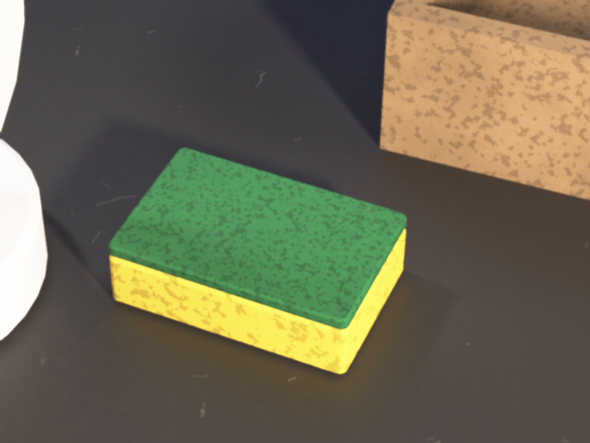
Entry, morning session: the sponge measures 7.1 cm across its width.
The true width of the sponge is 7.1 cm.
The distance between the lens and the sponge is 63.5 cm.
